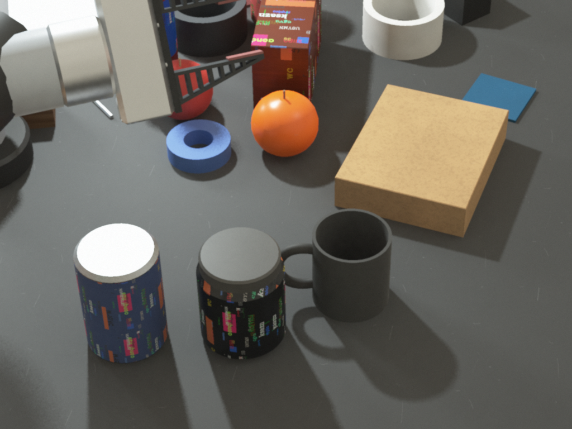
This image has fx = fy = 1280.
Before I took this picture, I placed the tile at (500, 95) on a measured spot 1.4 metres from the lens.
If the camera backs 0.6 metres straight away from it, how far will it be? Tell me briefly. That comes to 2 metres.
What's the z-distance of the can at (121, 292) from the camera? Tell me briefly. Depth: 1.058 metres.
